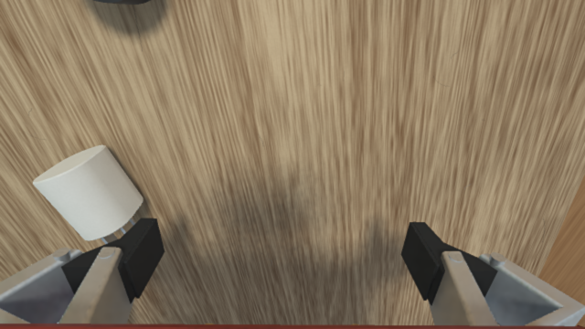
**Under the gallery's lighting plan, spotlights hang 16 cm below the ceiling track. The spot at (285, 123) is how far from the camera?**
The depth is 14 cm.

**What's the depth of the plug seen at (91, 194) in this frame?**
Roughly 12.2 cm from the viewpoint.

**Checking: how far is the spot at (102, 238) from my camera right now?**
Somewhere near 14 cm.

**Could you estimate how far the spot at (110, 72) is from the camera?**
The depth is 12.5 cm.

